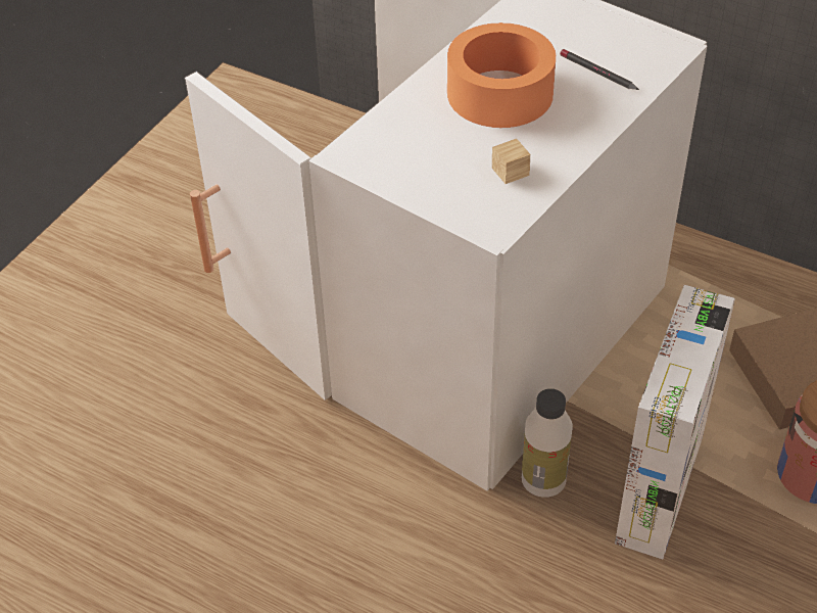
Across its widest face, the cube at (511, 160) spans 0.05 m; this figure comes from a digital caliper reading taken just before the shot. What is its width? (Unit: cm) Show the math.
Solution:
True size ≈ 5.0 cm (given)
No estimate is needed, so the answer is 5.0 cm.
